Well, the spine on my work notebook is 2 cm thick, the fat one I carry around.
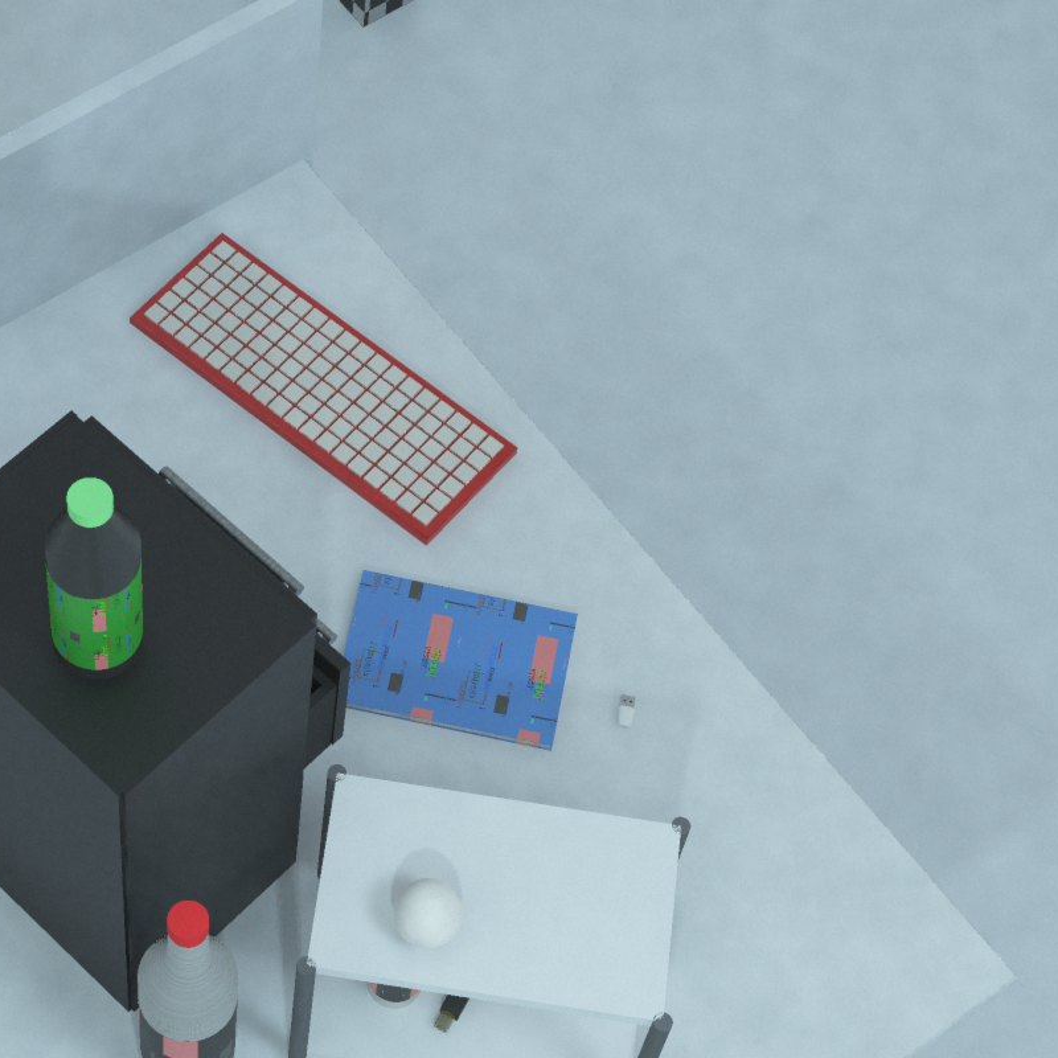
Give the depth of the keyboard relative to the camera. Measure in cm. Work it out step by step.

Actual size: about 35.7 cm
Edges: (176, 274), (473, 497)
Apparent size = sqrt((473 - 176)^2 + (497 - 274)^2) = 371 px
Focal length: about 2880 px
Depth = focal length * actual size / apparent size = 2880 * 35.7 / 371 = 277.1 cm
